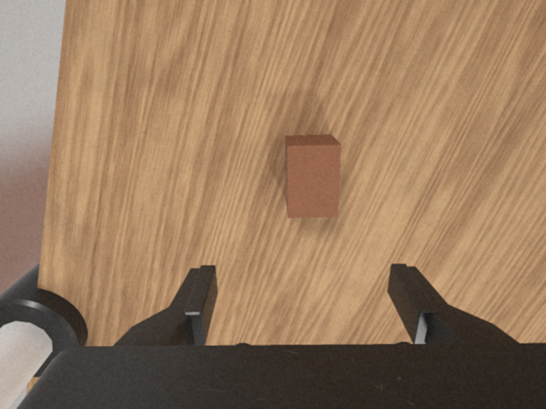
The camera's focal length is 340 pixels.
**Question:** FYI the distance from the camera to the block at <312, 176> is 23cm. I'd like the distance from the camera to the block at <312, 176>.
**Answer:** 23cm

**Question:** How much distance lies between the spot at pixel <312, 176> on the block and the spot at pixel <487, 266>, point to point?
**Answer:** ~19.4cm

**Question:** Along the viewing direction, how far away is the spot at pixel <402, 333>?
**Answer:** ~33cm

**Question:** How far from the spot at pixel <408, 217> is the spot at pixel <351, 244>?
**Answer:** ~5.2cm

